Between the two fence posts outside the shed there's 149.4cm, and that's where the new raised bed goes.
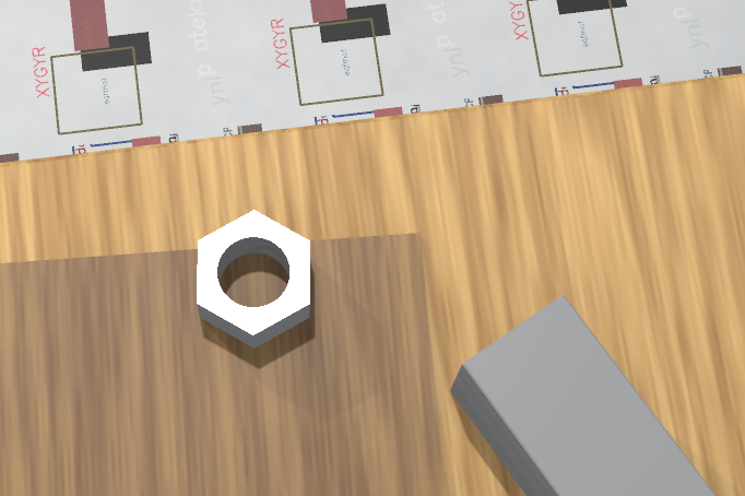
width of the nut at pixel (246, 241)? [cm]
About 3.2cm.
